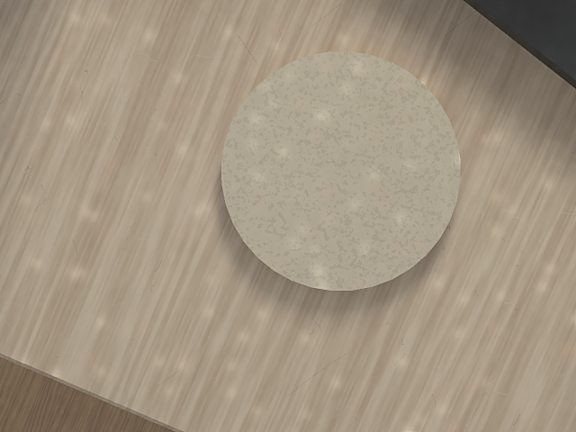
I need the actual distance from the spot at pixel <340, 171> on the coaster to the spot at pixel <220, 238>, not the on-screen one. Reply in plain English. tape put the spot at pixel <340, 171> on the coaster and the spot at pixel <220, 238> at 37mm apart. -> Straight-line distance, the spot at pixel <340, 171> on the coaster to the spot at pixel <220, 238>: 37mm.
